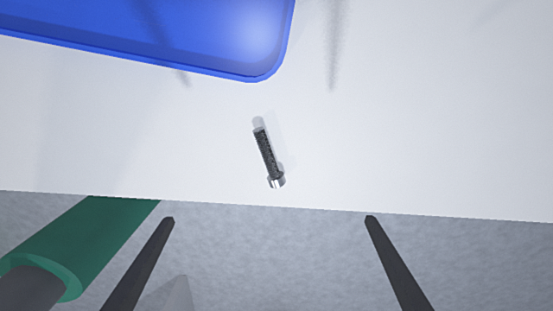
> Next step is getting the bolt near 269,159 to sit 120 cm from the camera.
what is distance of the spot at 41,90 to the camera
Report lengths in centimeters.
15.6
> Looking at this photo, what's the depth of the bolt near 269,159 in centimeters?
16.3
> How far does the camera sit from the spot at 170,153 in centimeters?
17.7
